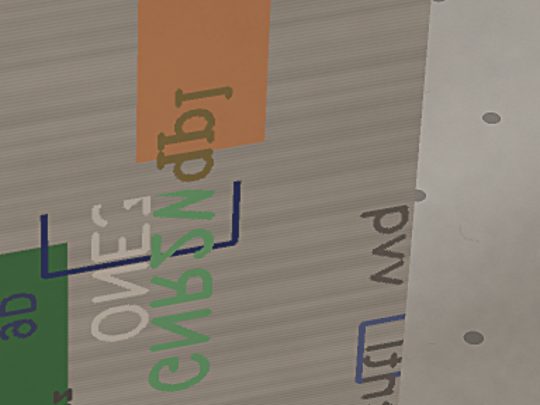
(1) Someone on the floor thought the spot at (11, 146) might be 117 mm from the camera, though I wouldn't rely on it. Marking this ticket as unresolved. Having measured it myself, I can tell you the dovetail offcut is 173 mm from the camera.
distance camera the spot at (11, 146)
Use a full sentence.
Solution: The spot at (11, 146) is at a depth of 465 mm.
